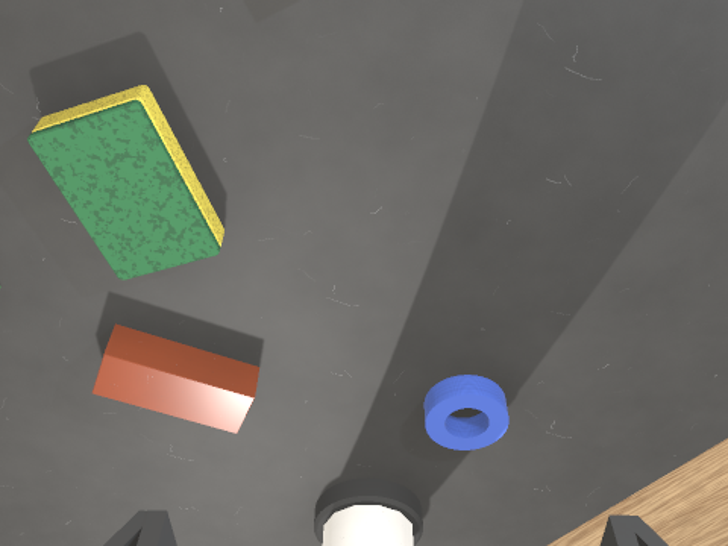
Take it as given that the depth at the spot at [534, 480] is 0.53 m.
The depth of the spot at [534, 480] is 0.53 m.
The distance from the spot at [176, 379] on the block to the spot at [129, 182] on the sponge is 0.12 m.
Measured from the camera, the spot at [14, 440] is 0.51 m away.
